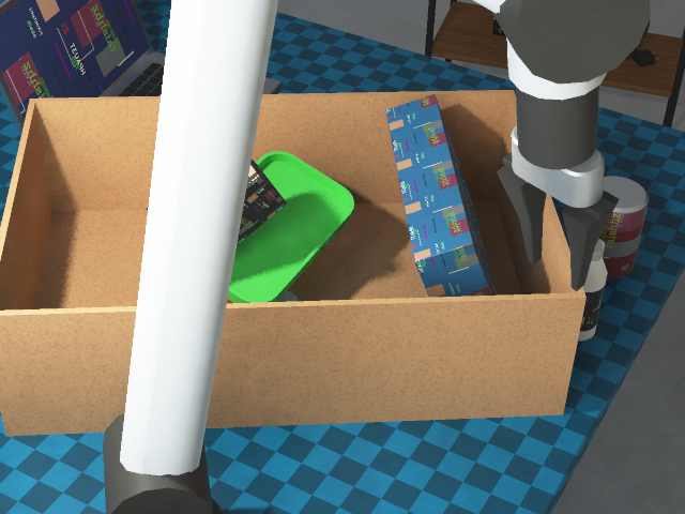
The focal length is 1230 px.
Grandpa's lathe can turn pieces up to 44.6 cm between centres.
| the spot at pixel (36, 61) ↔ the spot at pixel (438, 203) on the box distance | 65.2 cm. |
